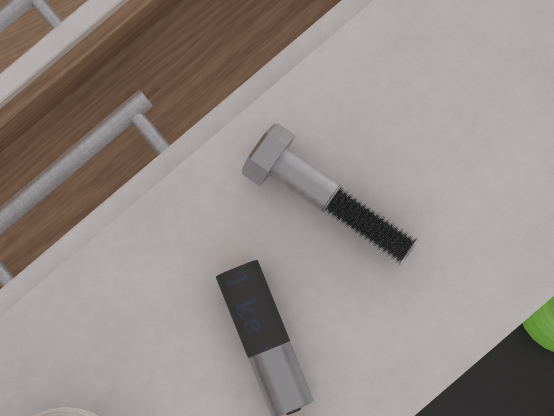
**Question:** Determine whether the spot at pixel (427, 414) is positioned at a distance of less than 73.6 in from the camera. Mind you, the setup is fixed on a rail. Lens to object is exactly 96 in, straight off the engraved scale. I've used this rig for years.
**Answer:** nope

